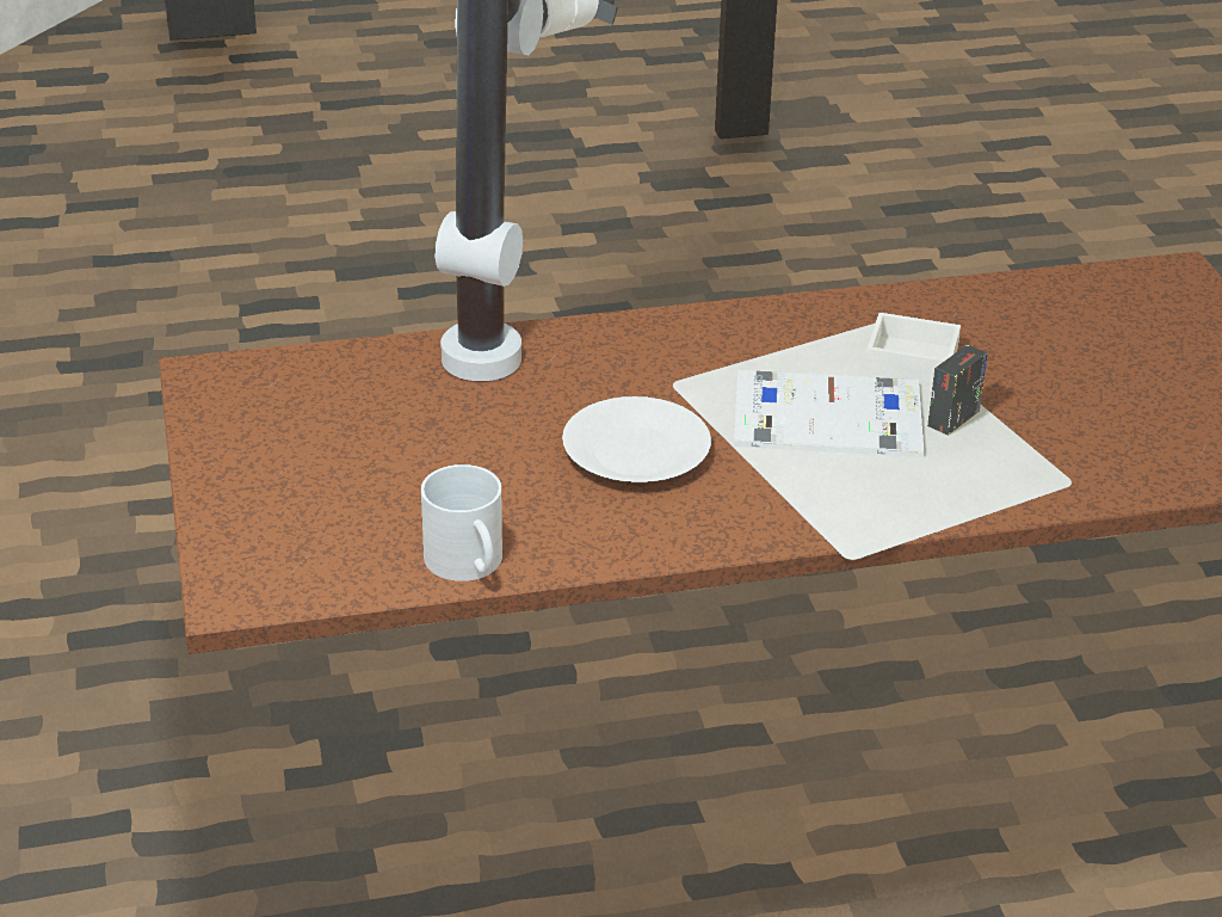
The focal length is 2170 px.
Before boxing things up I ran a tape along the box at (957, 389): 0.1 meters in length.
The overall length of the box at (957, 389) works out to 0.1 meters.
